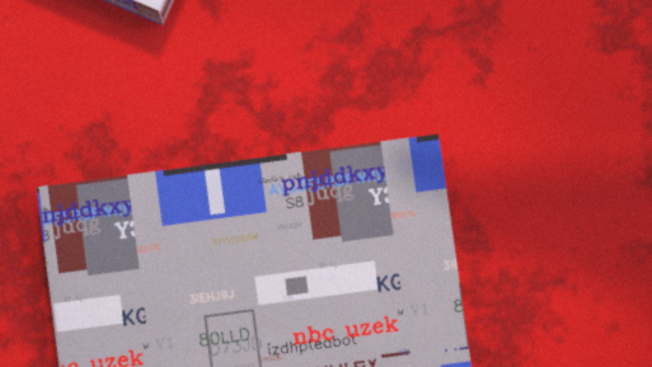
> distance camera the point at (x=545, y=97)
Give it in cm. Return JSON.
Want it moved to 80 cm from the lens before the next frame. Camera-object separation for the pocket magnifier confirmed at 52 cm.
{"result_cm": 88.5}
